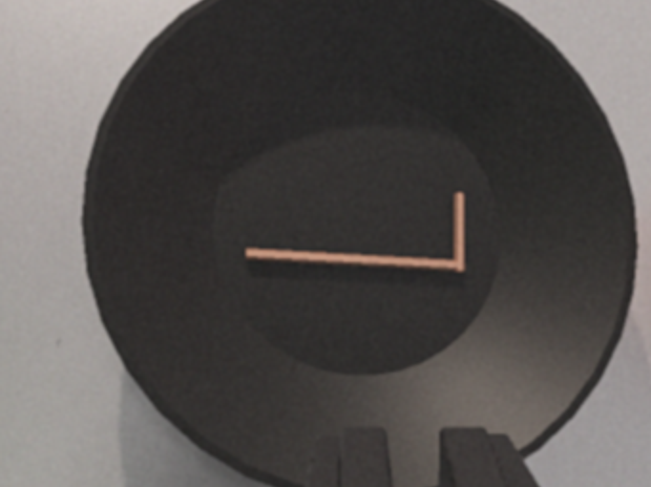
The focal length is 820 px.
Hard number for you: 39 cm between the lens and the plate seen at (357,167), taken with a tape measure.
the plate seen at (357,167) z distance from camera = 39 cm
